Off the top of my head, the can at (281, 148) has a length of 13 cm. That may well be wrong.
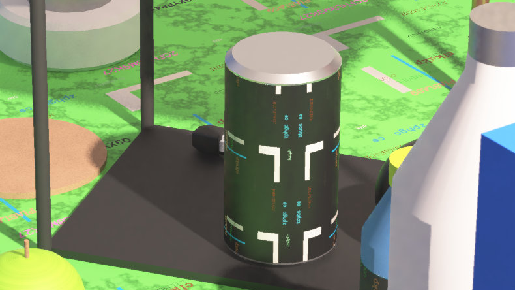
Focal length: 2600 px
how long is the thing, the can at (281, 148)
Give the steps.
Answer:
Distance ~ 148.8 cm
Endpoints: (281, 266), (283, 32)
Size in the image = sqrt((283 - 281)**2 + (266 - 32)**2) = 234 px
Actual size = distance * size in the image / focal length = 148.8 * 234 / 2600 = 13.4 cm
